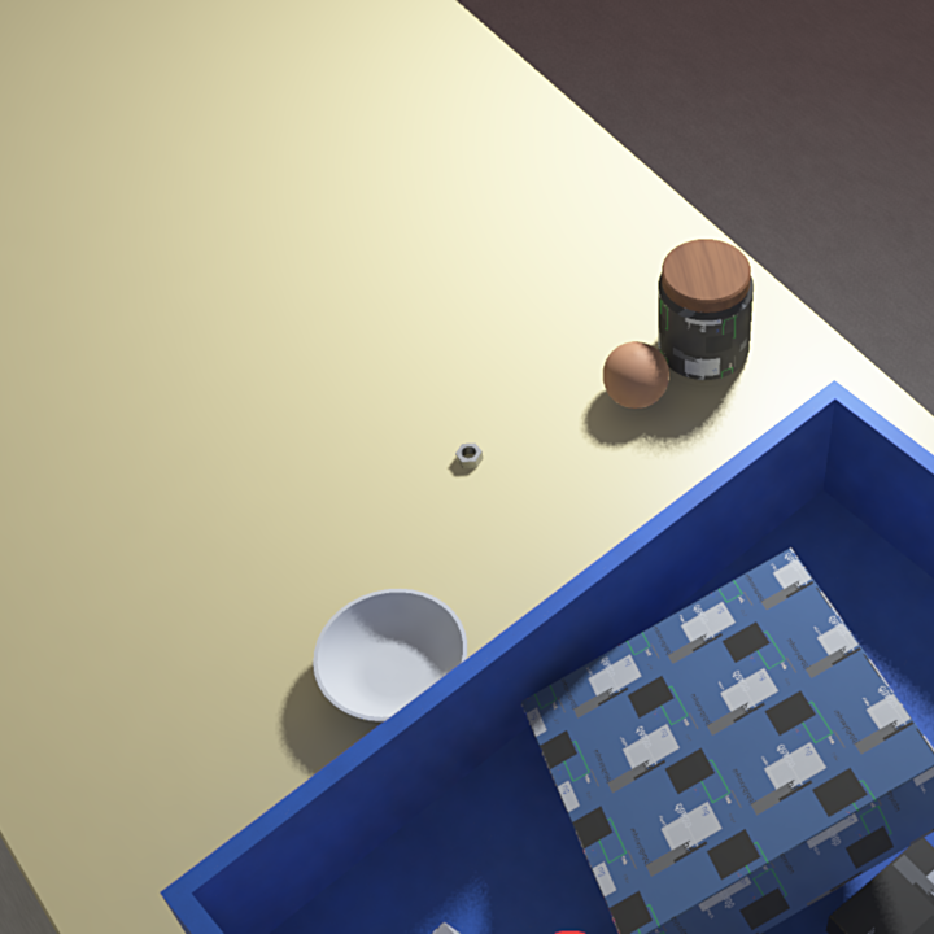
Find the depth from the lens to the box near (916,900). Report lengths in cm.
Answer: 106.1
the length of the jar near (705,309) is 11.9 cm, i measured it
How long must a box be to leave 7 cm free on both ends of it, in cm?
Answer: 25.9
